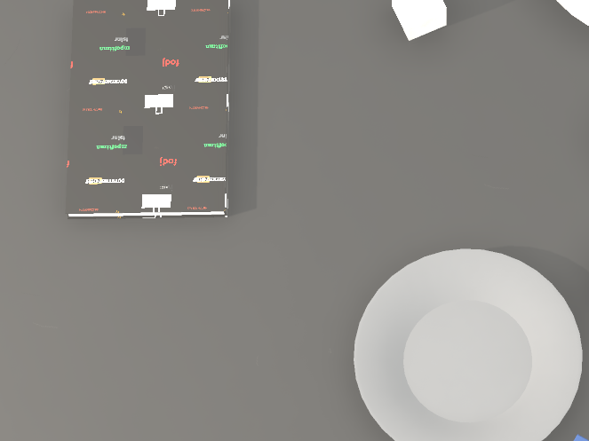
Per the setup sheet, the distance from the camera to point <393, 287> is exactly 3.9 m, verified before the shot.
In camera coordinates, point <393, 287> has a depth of 3.9 m.
